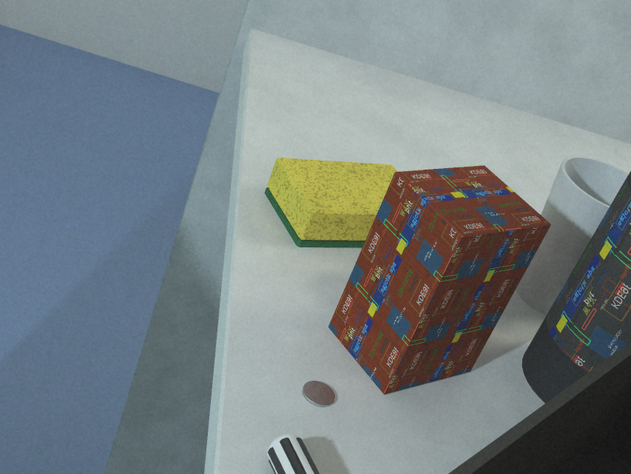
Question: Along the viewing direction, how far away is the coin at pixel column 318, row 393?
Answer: approximately 59 centimetres

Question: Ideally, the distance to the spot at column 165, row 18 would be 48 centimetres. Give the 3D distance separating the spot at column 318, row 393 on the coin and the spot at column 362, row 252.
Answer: approximately 9.2 centimetres

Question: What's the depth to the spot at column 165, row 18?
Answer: approximately 287.5 centimetres

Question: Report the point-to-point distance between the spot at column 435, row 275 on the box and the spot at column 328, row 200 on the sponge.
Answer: approximately 17 centimetres

